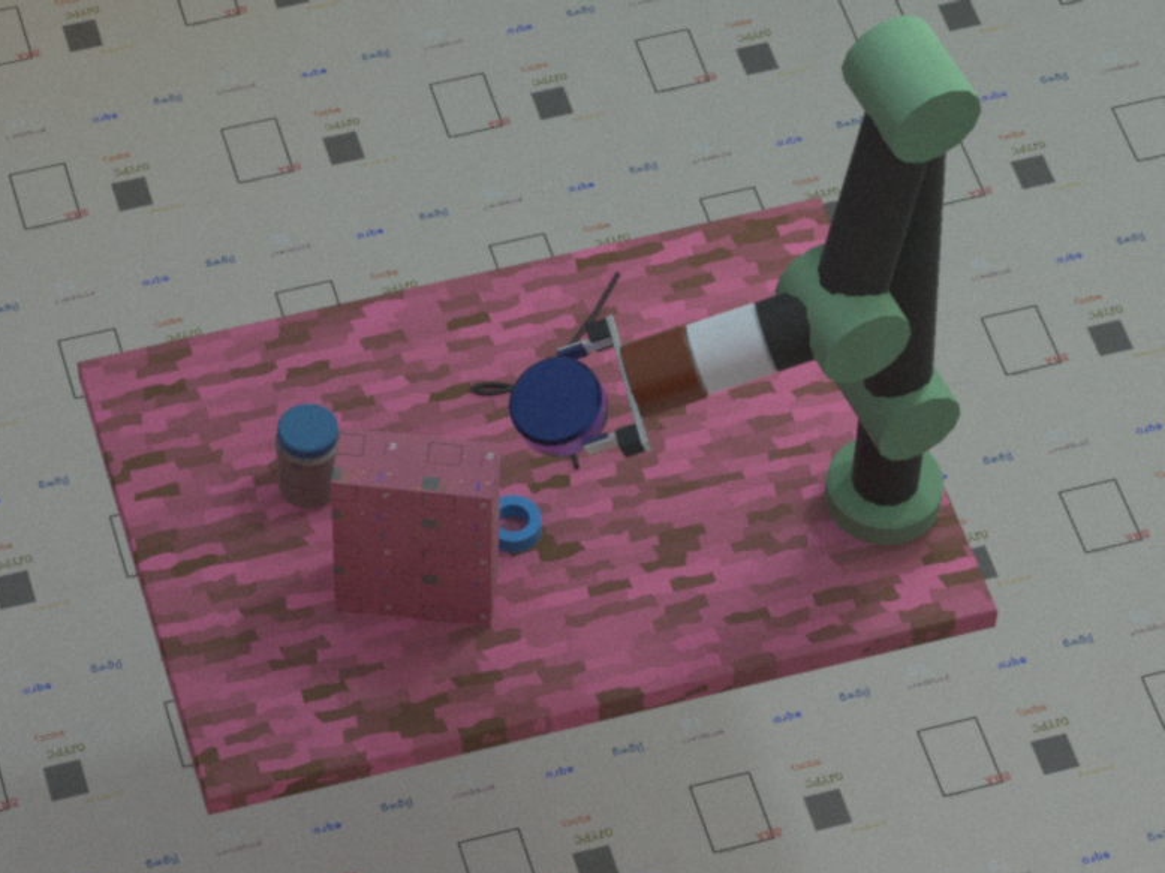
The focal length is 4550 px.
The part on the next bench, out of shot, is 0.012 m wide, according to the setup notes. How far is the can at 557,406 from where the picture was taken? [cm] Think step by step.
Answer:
True size ≈ 8.6 cm
Endpoints: (524, 440), (592, 371)
Size in the image = √((592 − 524)² + (440 − 371)²) = 97 px
Distance from the camera = focal length × true size ÷ size in the image = 4550 × 8.6 ÷ 97 = 403.4 cm
